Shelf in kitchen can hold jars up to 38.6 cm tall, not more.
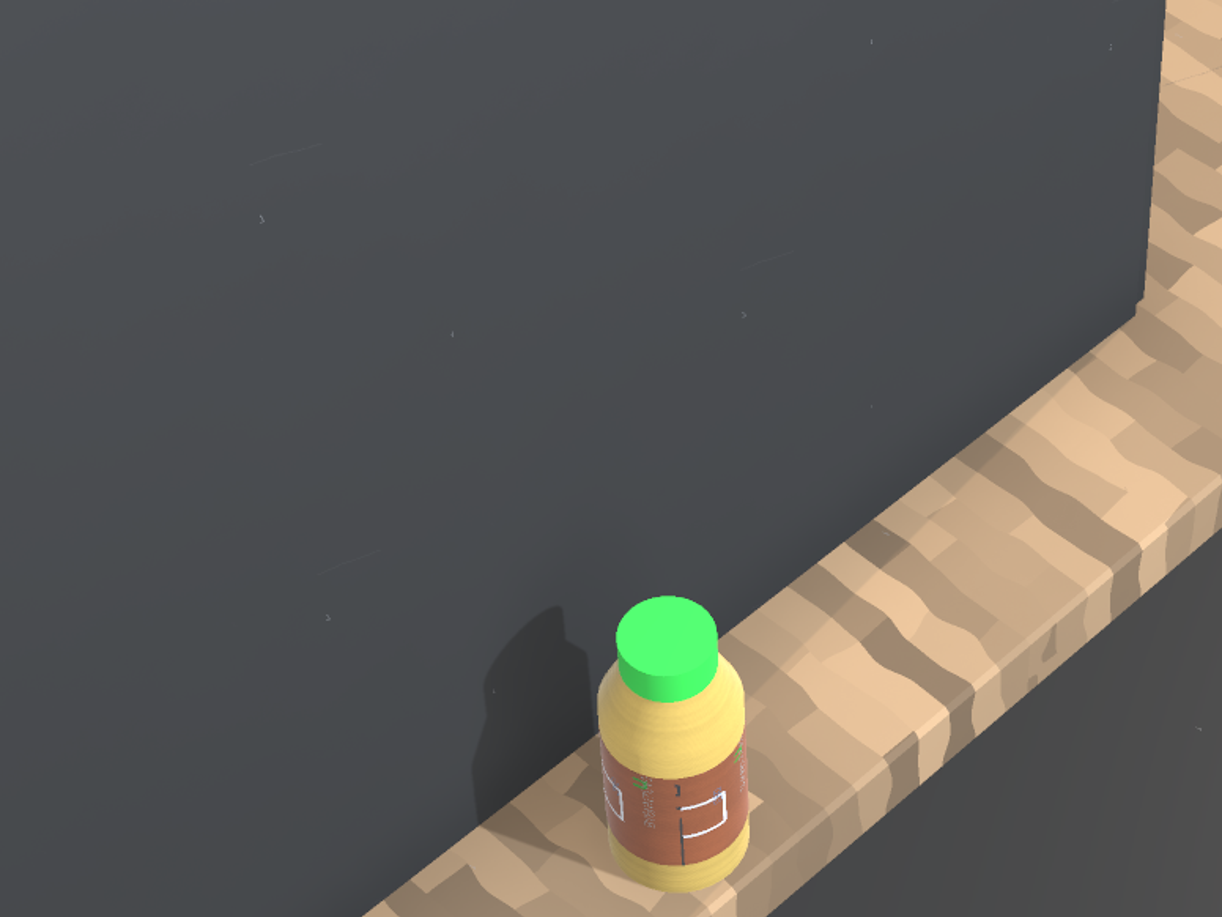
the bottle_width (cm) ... 4.4
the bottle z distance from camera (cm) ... 119
